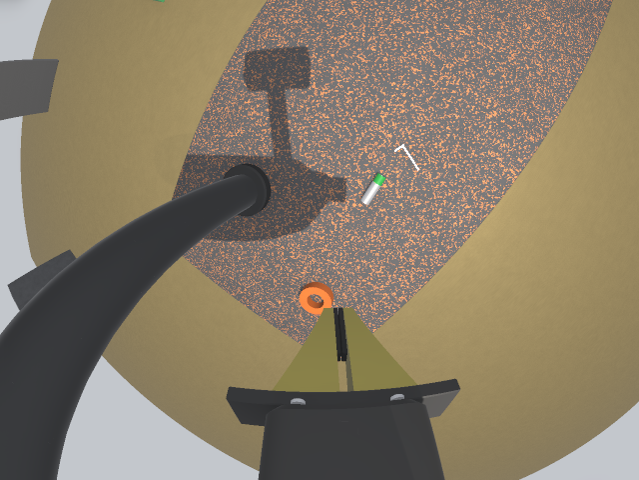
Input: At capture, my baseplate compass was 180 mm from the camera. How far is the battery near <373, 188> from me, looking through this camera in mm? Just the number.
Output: 372
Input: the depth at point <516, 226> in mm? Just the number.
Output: 931
